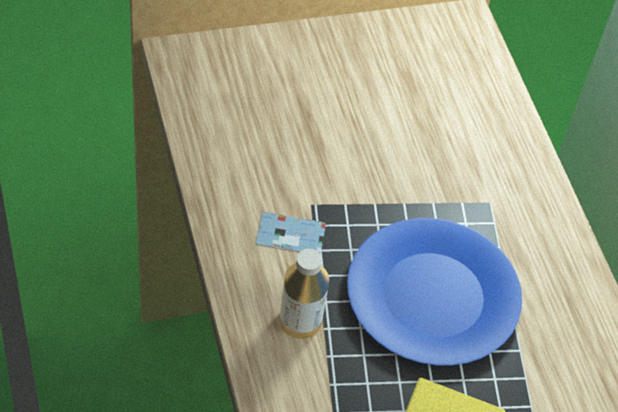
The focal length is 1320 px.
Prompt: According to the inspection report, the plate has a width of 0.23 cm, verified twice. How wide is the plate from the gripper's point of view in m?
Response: Roughly 0.23 metres. The 0.23 cm figure must have the wrong number or unit.

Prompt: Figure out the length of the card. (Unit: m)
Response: ~0.09 metres

